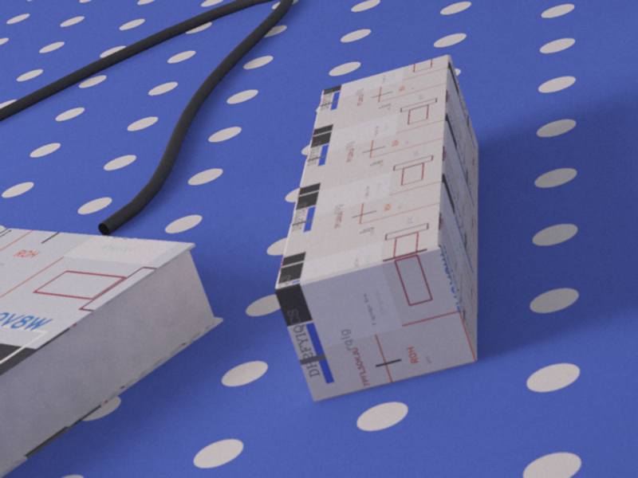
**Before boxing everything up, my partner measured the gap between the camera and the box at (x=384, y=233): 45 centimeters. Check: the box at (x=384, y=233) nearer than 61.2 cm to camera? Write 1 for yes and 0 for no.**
1

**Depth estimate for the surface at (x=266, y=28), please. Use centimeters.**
77.4 cm

